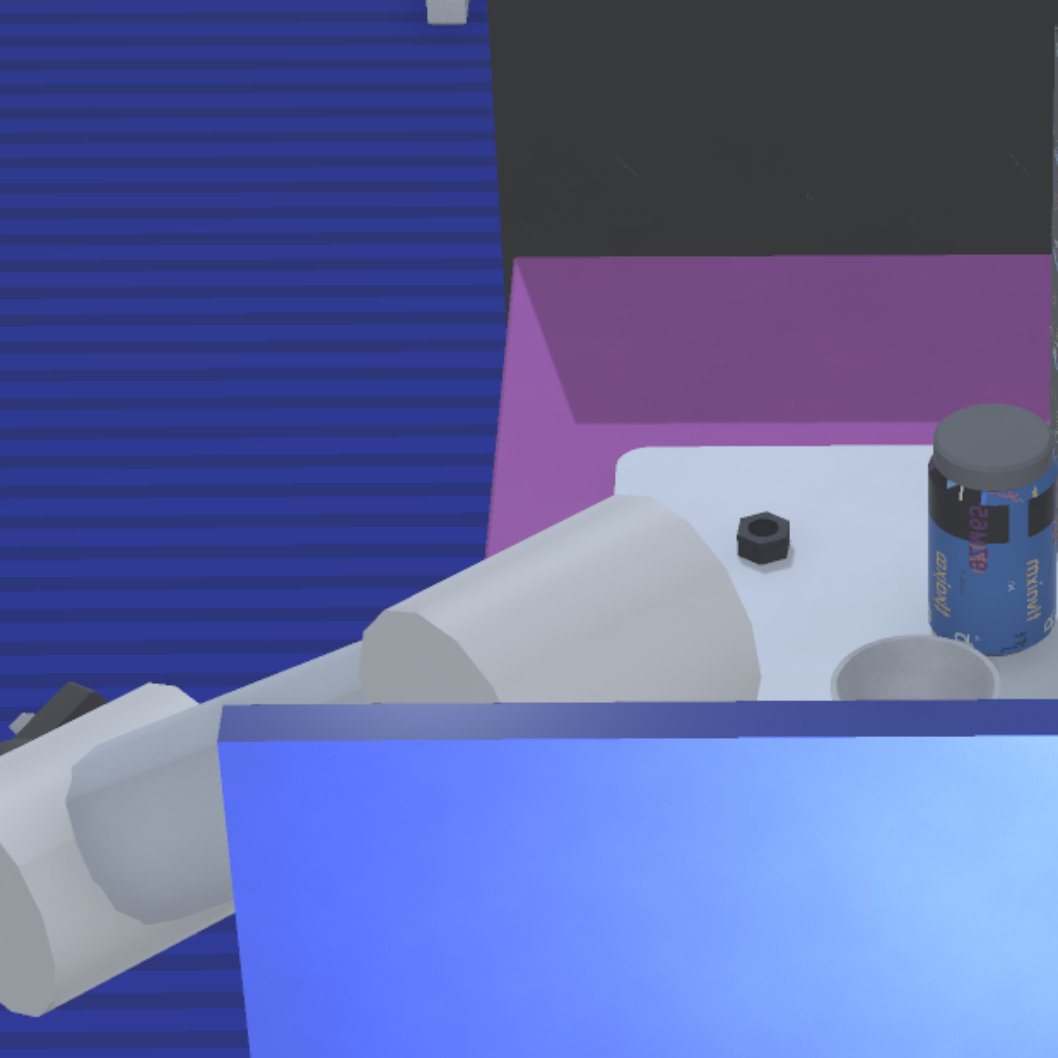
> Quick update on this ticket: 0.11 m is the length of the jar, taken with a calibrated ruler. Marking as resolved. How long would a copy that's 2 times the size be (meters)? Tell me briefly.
Going by the figure you gave, it's 0.22 m.
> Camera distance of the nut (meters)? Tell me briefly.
The camera is 2.36 m from the nut.
